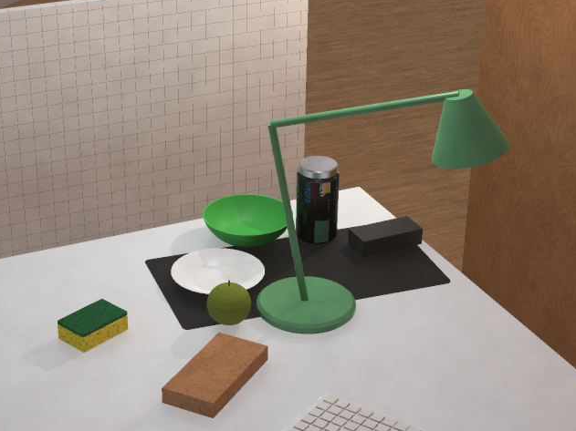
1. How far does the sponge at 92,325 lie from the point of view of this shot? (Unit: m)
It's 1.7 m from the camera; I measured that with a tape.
1.7
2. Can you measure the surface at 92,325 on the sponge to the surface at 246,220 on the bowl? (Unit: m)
0.4
